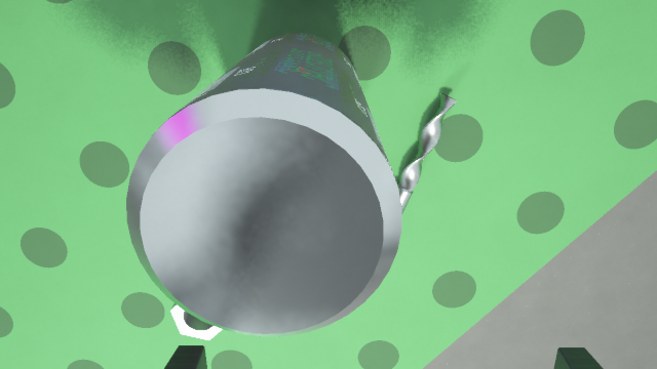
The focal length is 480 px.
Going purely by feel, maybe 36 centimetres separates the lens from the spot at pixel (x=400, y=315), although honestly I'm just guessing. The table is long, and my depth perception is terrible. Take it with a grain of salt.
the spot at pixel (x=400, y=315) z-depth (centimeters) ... 25.8
